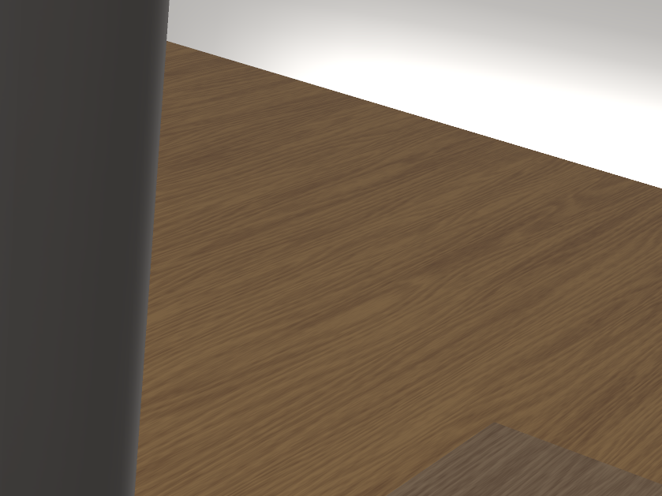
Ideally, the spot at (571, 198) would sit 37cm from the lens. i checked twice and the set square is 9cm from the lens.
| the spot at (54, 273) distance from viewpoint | 41cm |
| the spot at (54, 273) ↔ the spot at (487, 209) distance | 402cm |
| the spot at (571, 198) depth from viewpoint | 461cm |
